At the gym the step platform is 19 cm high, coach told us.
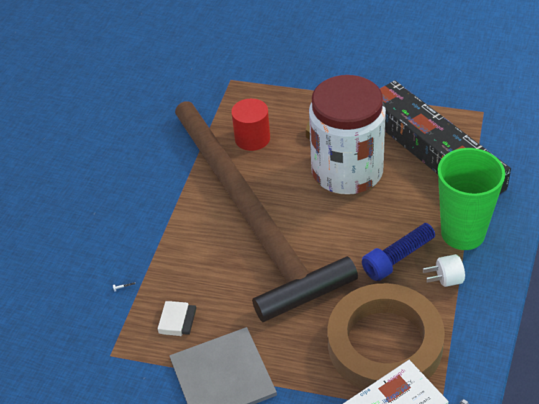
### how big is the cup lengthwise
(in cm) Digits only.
11

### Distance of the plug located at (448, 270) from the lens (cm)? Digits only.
96.8

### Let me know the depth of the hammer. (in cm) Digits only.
101.5

